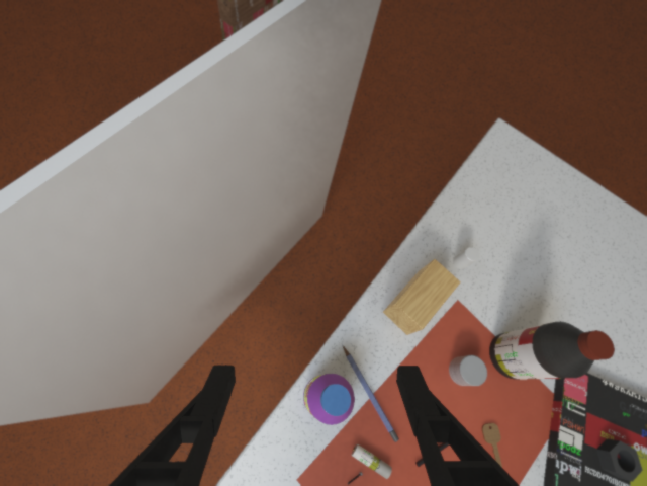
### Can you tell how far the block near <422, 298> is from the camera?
~0.461 metres

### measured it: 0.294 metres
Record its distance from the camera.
0.294 metres

